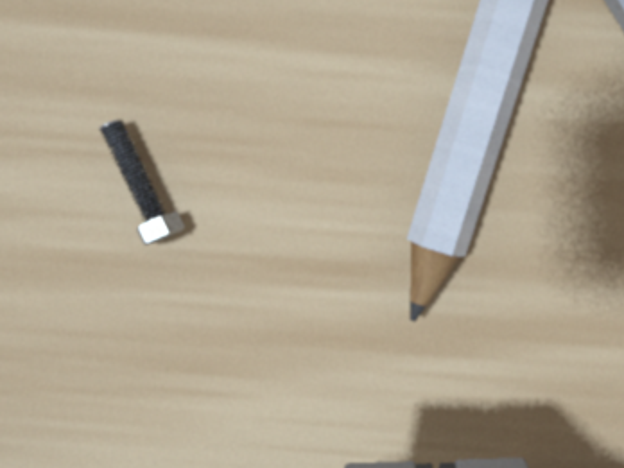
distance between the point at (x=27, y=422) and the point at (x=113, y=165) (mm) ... 46
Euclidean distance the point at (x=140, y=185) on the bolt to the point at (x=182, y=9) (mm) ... 27
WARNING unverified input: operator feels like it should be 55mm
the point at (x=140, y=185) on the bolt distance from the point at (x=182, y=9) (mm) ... 27
